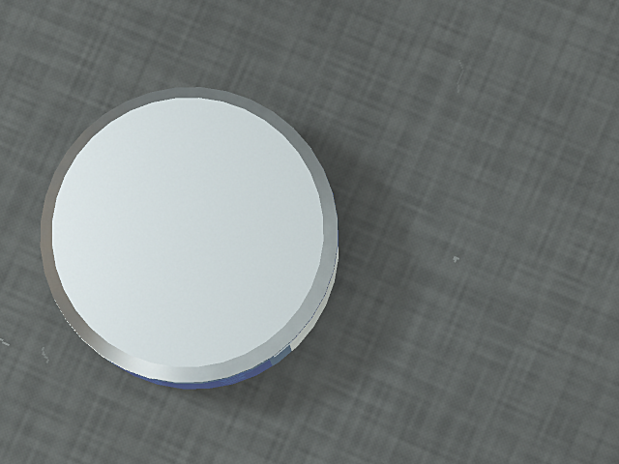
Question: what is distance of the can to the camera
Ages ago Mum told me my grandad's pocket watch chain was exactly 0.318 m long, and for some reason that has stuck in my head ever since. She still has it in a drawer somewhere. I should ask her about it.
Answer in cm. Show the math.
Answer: Actual size ≈ 8.4 cm
Opposite edges: (41, 237), (338, 237)
Size in pixels = 338 - 41 = 297 px
Focal length ≈ 2010 px
Depth = focal length * actual size / size in pixels = 2010 * 8.4 / 297 = 56.8 cm
